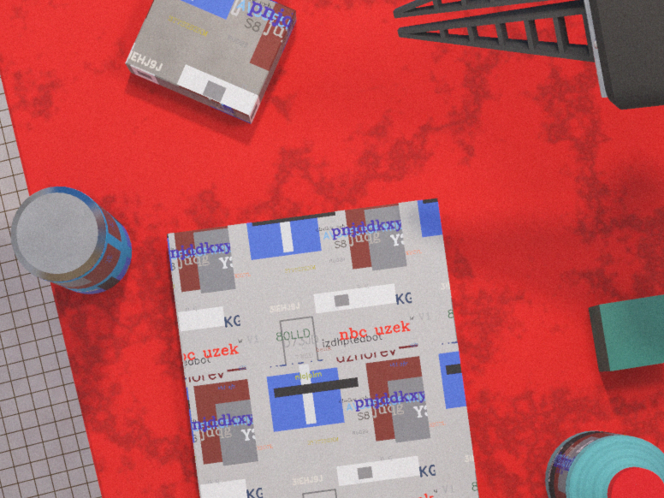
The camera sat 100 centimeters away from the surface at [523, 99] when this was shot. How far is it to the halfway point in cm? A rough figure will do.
50 centimeters
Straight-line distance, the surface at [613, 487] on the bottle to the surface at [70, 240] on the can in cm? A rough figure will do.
approx. 31 centimeters
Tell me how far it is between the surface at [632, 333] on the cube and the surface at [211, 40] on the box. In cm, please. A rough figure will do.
approx. 30 centimeters
